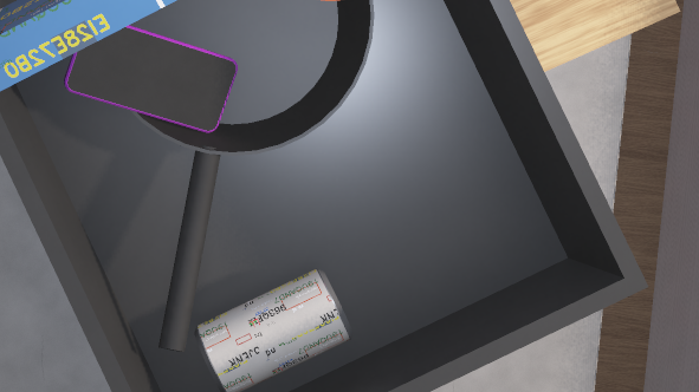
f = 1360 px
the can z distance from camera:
44.4 in
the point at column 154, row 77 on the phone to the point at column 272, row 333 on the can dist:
9.3 in
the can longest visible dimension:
4.7 in
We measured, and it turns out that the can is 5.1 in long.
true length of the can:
5.1 in
